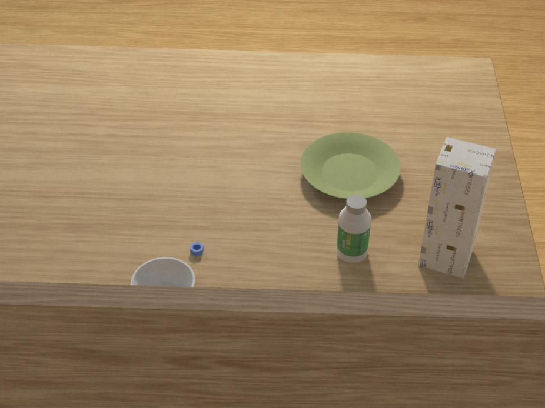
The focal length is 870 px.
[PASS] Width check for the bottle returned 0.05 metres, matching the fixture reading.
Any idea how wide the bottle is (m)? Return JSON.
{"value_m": 0.05}
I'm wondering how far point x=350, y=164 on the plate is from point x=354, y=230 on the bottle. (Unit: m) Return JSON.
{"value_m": 0.25}
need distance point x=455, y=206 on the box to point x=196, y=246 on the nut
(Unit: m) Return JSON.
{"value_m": 0.43}
